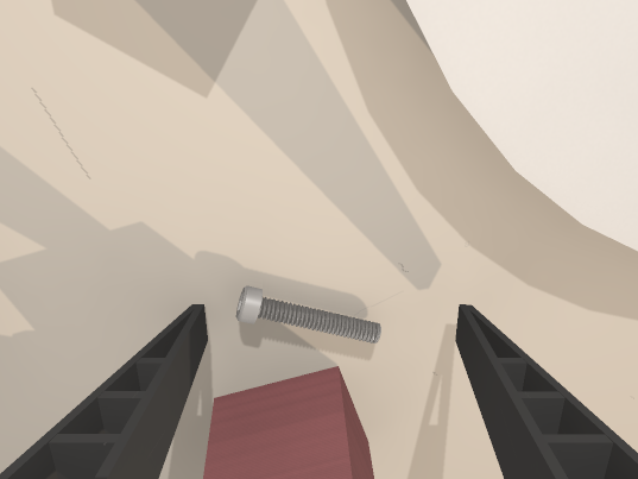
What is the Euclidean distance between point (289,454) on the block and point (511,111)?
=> 10 centimetres
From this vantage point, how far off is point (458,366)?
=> 15.7 centimetres
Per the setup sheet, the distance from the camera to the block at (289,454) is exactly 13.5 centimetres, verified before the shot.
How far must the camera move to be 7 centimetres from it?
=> 6.5 centimetres
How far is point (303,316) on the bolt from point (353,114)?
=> 5.5 centimetres
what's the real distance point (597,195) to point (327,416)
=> 8.9 centimetres
